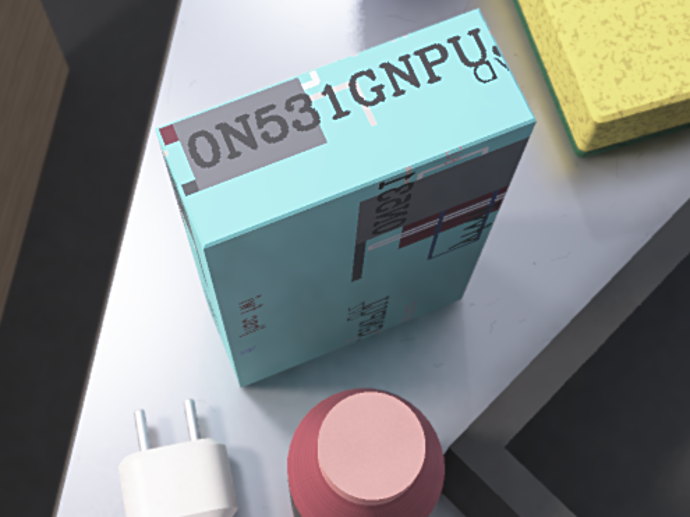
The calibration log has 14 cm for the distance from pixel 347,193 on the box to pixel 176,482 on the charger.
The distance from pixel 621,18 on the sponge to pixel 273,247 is 18 cm.
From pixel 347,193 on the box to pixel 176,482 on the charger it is 14 cm.
